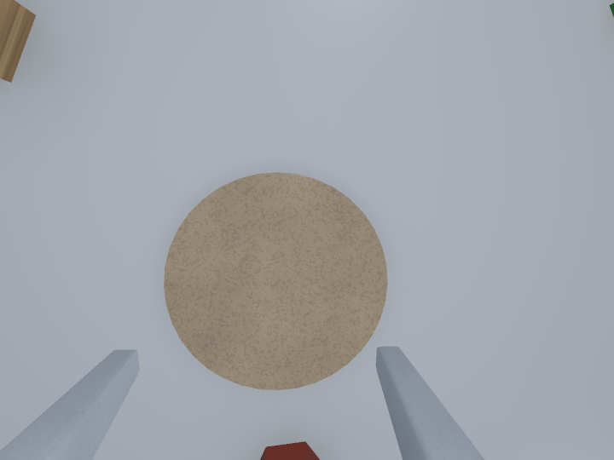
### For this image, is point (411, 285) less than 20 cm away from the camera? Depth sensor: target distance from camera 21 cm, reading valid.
No

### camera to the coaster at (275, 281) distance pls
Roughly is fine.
Approximately 20 cm

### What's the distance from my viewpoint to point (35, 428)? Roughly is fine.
Approximately 9 cm

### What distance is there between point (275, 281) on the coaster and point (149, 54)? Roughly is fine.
Approximately 12 cm

